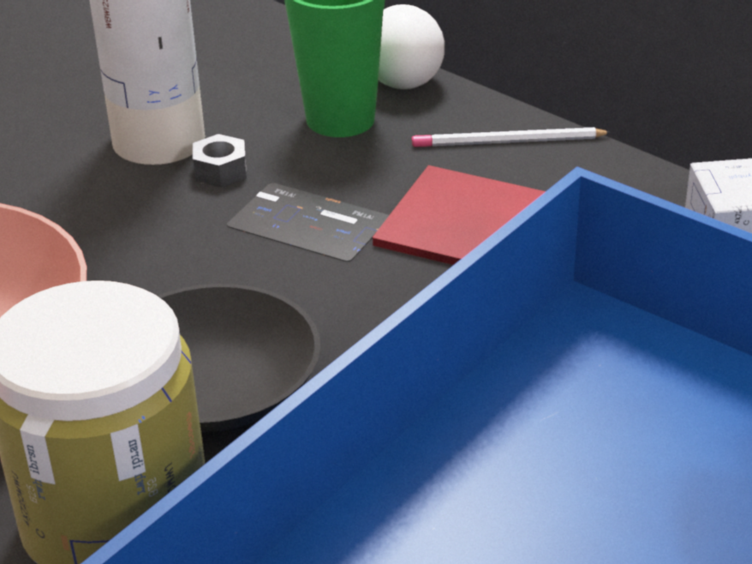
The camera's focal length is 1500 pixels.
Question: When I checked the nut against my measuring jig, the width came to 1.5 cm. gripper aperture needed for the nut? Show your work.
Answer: Real size ≈ 1.5 cm (as stated)
There's nothing to calculate: the width is 1.5 cm.
